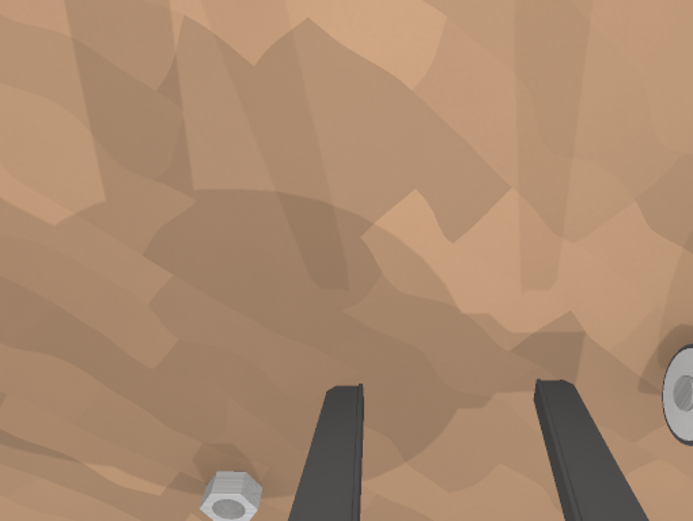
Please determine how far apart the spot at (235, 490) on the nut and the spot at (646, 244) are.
Roughly 113 mm in a straight line.
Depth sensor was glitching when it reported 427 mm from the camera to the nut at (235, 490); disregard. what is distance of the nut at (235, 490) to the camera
The camera is 159 mm from the nut at (235, 490).
